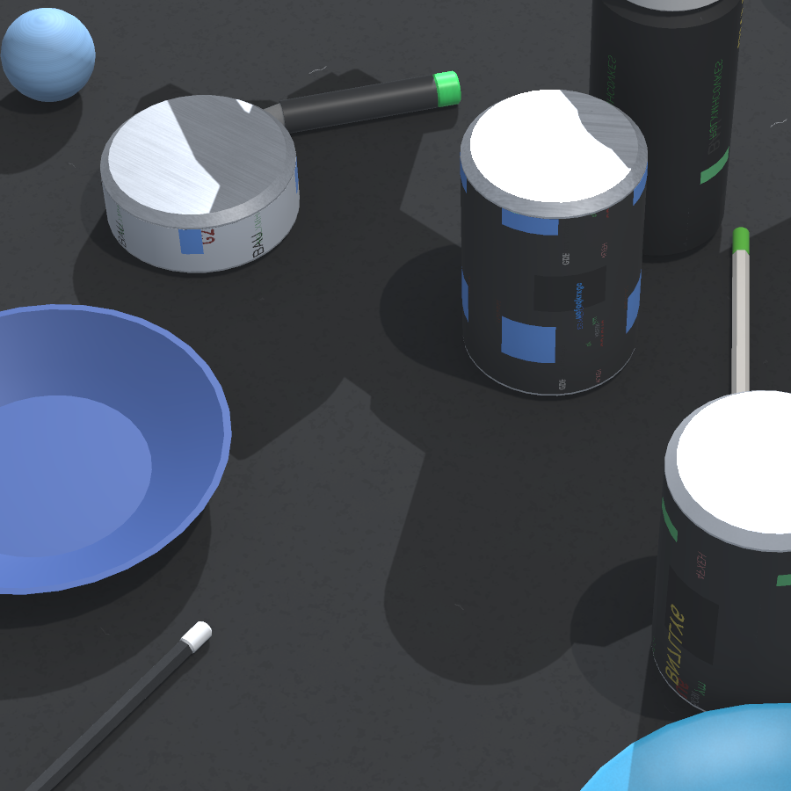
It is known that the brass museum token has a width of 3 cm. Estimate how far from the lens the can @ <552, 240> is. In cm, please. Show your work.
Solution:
Physical size ≈ 7.2 cm
Edge pixels: (461, 242), (642, 242)
Apparent size = 642 - 461 = 181 px
Focal length ≈ 2530 px
Distance = focal length · physical size / apparent size = 2530 · 7.2 / 181 = 100.6 cm
